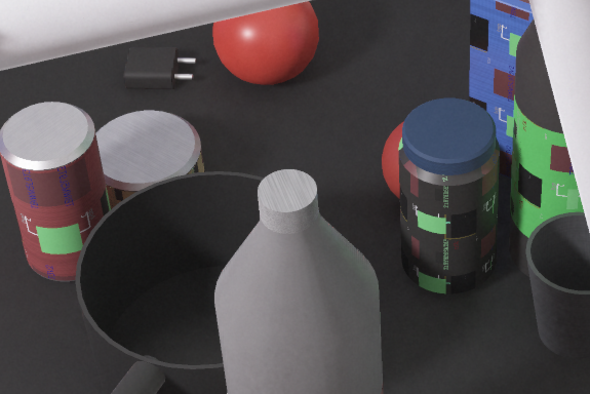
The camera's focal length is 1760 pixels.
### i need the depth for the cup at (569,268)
Around 1.201 metres.

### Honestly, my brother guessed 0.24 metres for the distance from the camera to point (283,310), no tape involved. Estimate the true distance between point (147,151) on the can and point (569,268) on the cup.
Approximately 0.325 metres.

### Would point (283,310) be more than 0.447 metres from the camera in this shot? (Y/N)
Y

